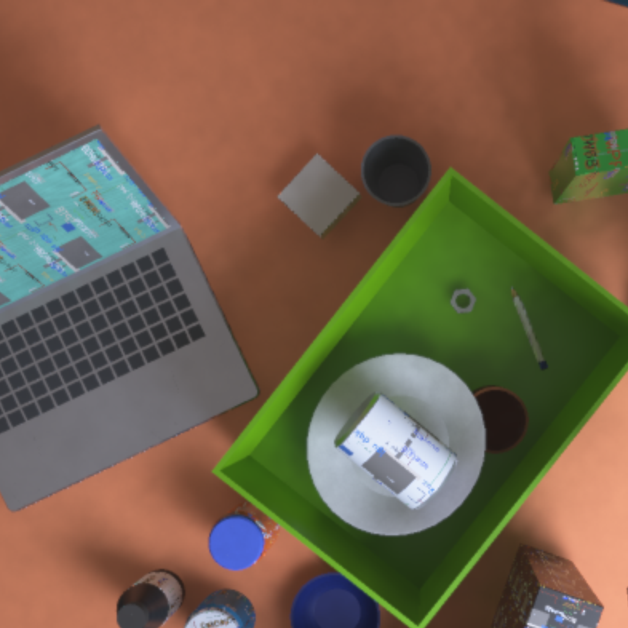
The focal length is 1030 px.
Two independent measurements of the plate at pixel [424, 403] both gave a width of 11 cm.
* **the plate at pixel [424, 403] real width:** 11 cm
